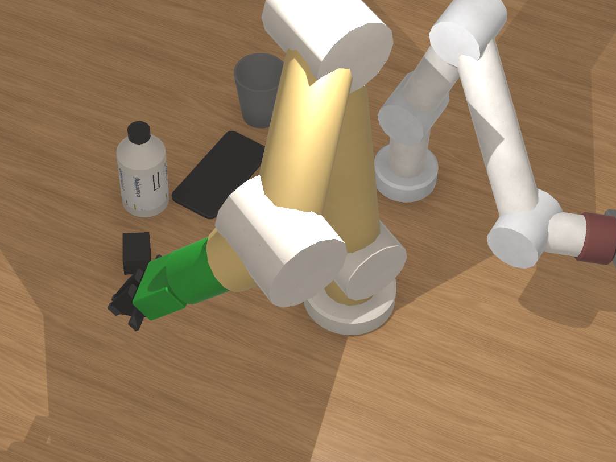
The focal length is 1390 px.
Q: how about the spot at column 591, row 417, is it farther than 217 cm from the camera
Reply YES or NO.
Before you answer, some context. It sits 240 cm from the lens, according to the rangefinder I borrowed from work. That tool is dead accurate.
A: YES.
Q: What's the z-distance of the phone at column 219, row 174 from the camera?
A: 269 cm.
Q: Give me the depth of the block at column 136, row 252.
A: 253 cm.
